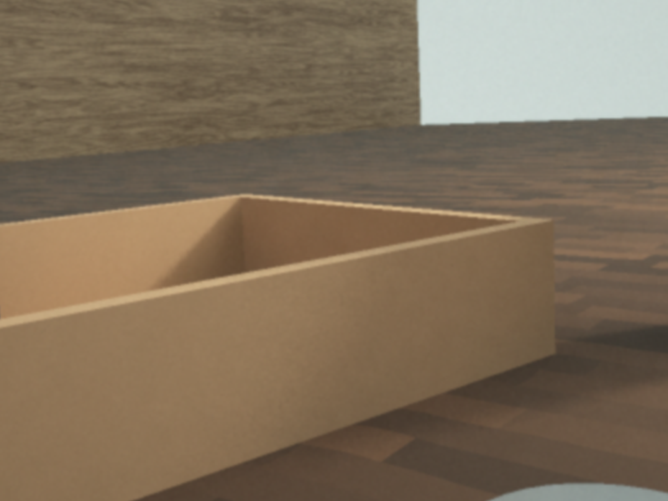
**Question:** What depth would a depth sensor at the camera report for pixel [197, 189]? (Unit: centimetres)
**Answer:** 162.4cm.

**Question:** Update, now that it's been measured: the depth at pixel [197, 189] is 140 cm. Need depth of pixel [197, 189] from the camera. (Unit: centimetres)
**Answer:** 140cm.

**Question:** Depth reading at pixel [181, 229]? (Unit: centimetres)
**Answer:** 56.3cm.

